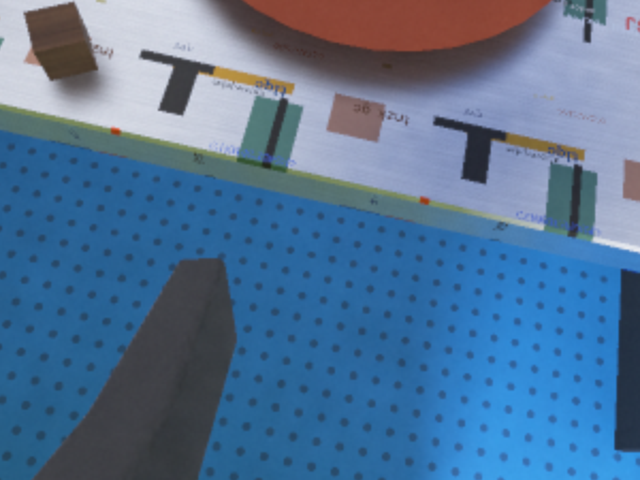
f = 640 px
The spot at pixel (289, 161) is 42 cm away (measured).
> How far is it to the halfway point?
It works out to 21 cm.
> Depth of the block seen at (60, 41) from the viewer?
The camera depth at the block seen at (60, 41) is 40.3 cm.
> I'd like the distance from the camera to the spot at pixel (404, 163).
The camera depth at the spot at pixel (404, 163) is 42.4 cm.
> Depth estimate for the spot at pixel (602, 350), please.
The depth of the spot at pixel (602, 350) is 135 cm.
